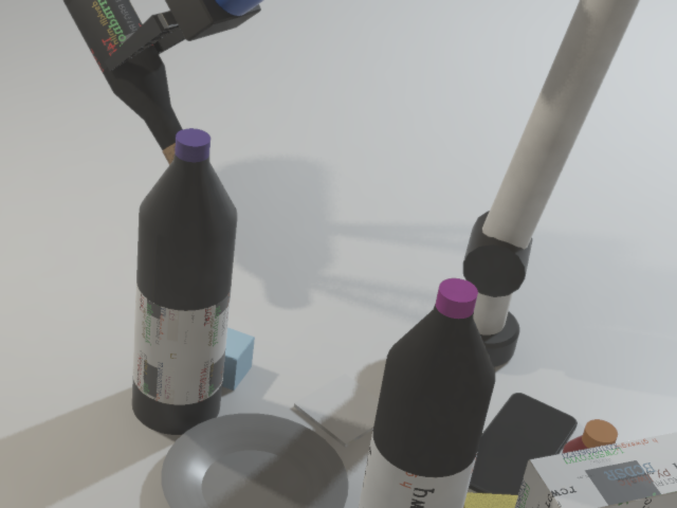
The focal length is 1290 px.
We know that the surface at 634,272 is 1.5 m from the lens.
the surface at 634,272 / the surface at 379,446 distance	0.607 m
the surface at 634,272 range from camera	1.5 m
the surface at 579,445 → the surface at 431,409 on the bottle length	0.229 m
